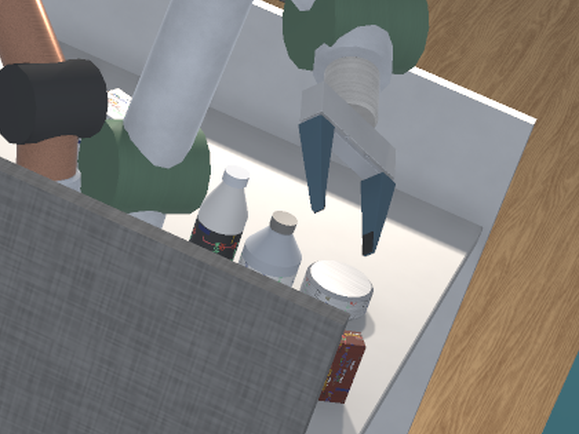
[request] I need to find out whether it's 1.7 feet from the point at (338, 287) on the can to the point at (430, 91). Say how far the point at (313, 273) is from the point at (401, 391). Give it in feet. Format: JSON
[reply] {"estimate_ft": 1.6}
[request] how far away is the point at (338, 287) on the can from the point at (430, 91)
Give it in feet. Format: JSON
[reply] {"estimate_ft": 1.3}
